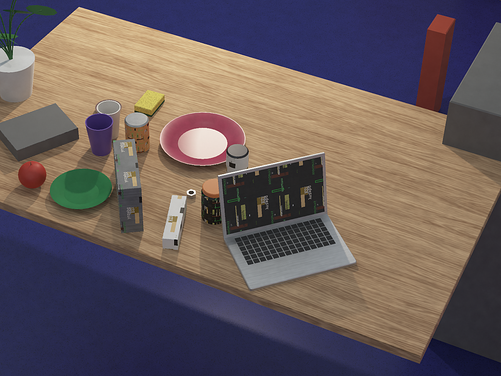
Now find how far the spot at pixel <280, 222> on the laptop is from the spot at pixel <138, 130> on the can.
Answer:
0.54 meters
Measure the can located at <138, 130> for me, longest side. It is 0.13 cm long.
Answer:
Roughly 0.13 meters. The 0.13 cm figure must have the wrong number or unit.
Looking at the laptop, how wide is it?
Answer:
0.32 meters
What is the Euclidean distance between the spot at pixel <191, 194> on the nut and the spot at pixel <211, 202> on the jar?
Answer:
0.17 meters
